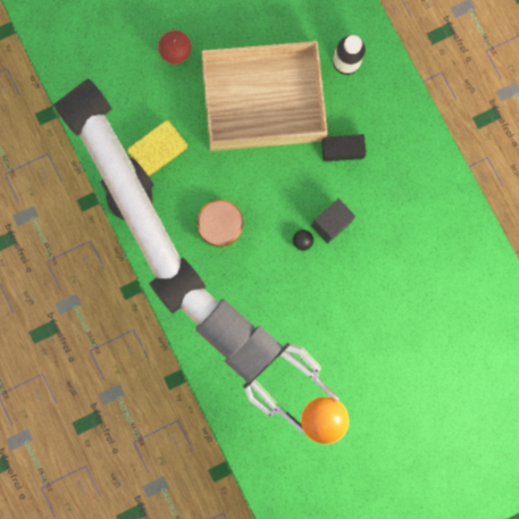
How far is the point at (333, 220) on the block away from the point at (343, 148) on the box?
15 cm
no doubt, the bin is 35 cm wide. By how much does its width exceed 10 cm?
25 cm
